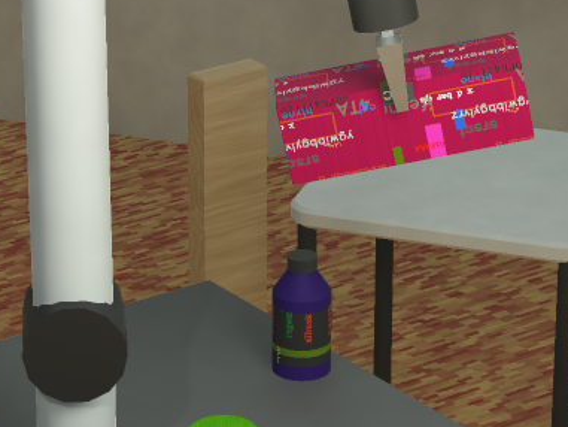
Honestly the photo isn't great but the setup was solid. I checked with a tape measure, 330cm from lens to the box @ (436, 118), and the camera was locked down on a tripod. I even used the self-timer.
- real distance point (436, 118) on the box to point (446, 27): 351cm
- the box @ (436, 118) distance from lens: 330cm
